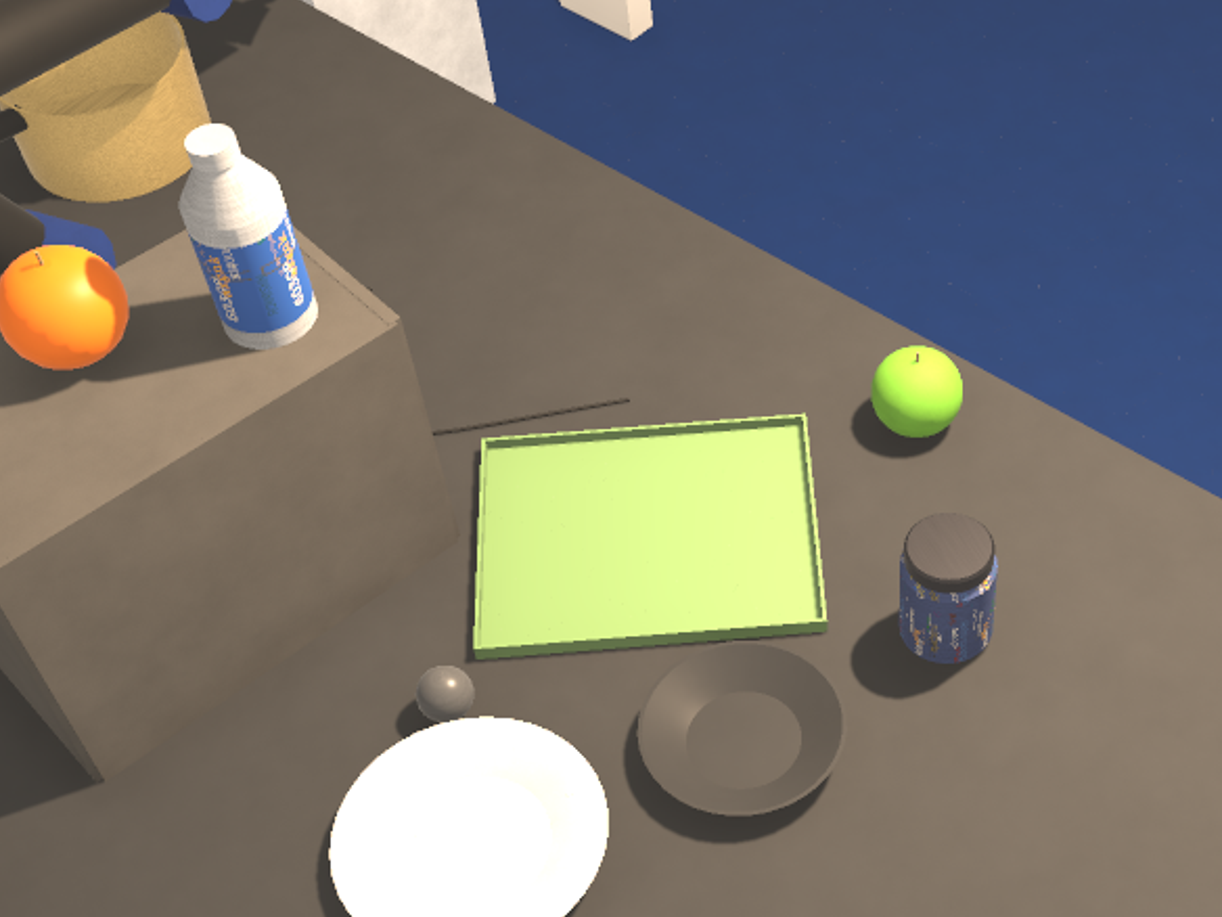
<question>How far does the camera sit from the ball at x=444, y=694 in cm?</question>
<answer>~131.6 cm</answer>
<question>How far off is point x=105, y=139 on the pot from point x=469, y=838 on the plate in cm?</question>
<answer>~75.9 cm</answer>
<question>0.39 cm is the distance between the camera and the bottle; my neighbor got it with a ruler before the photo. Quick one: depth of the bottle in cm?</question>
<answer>It looks closer to 118.6 cm, so I'd double-check that 0.39 cm.</answer>
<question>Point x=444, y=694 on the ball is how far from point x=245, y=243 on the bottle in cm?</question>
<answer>~32.9 cm</answer>
